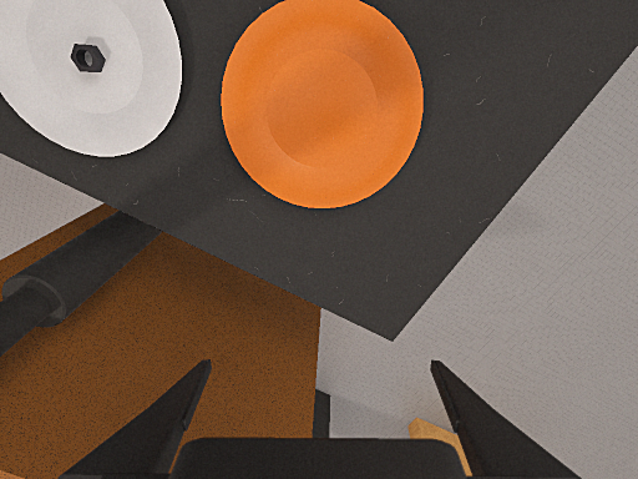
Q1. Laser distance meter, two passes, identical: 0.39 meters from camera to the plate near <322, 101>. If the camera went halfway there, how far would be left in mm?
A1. 195 millimetres

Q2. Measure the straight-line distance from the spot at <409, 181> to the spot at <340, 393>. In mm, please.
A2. Roughly 1450 millimetres

